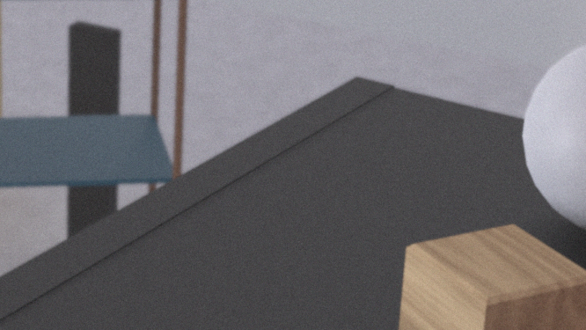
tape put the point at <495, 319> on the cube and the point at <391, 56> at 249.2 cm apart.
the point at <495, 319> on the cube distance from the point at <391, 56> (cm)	249.2
